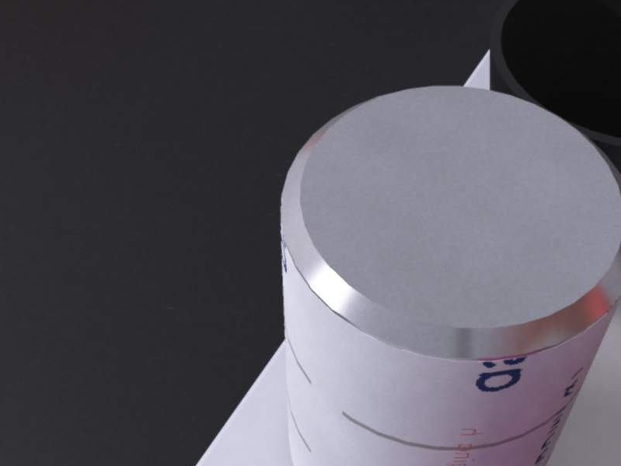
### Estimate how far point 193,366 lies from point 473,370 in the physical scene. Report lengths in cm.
102.4 cm

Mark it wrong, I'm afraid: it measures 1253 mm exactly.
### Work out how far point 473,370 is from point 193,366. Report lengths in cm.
125.3 cm

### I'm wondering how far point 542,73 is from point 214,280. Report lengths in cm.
119.9 cm

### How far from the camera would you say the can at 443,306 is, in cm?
21.7 cm

